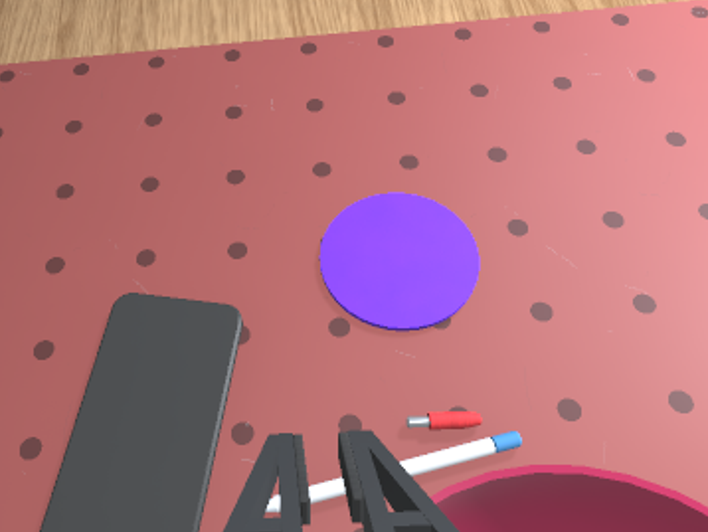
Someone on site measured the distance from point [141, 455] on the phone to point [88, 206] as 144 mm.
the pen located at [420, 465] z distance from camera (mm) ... 245
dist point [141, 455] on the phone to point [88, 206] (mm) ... 144
